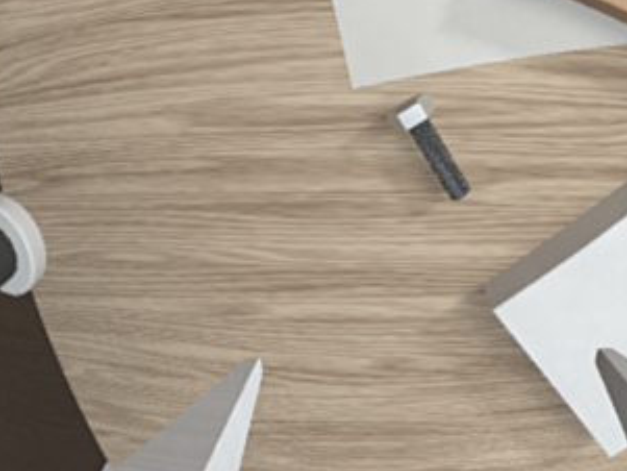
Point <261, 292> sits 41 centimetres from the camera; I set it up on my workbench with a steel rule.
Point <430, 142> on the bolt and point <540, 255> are 13 centimetres apart.
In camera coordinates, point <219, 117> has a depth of 35 centimetres.
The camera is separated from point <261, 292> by 41 centimetres.
